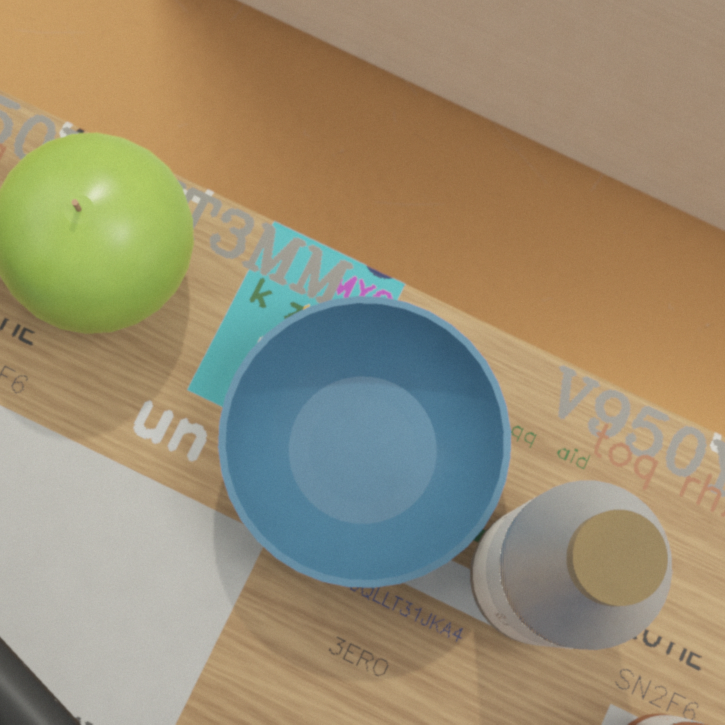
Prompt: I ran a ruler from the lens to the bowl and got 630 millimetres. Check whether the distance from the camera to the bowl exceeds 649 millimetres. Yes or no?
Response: no

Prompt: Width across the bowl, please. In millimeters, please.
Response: 113 millimetres

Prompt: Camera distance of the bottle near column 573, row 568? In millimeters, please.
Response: 453 millimetres

